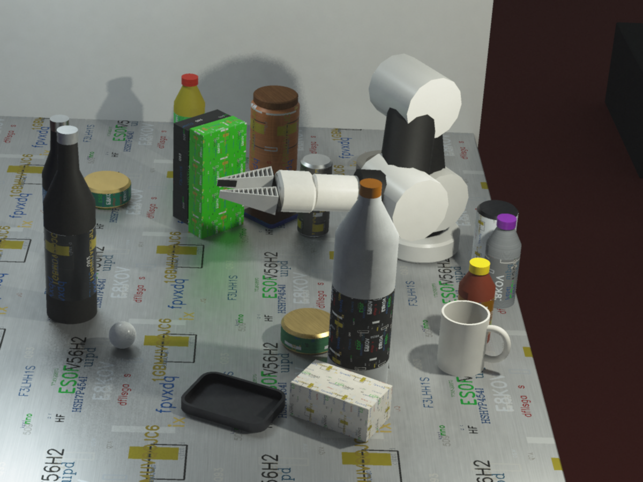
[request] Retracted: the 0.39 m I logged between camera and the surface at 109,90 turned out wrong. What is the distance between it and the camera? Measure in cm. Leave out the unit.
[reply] 304
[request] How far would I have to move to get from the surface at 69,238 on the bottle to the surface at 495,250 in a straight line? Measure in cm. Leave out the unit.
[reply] 65
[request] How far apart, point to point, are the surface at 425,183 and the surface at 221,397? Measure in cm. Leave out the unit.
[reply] 46
